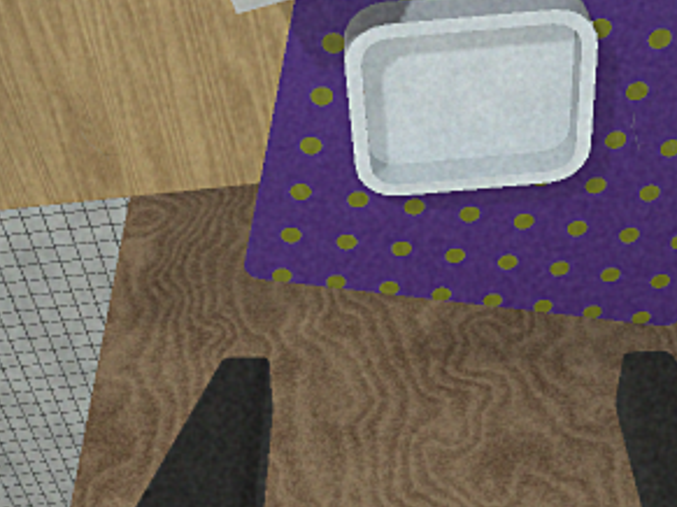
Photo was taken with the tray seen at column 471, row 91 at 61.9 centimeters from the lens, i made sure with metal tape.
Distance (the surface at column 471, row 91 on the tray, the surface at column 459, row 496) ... 50.9 centimeters
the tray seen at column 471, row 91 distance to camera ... 61.9 centimeters
